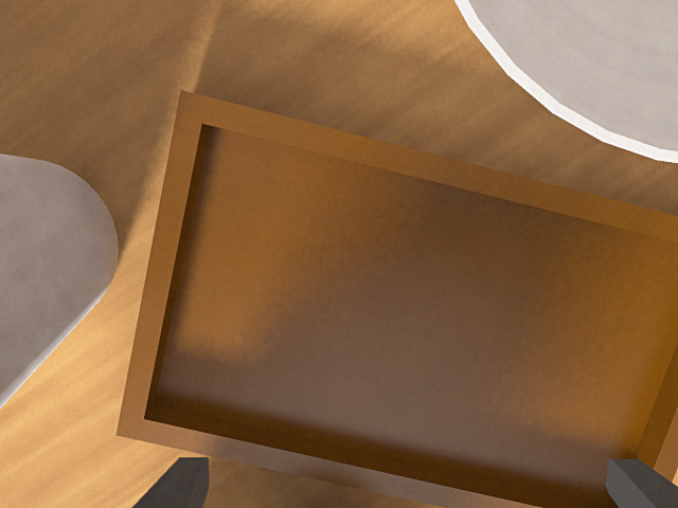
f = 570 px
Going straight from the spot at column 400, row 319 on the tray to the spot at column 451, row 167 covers 5 cm.
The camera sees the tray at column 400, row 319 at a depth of 20 cm.
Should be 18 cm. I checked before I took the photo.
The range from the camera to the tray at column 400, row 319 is 18 cm.
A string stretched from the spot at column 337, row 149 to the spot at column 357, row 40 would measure 3 cm.
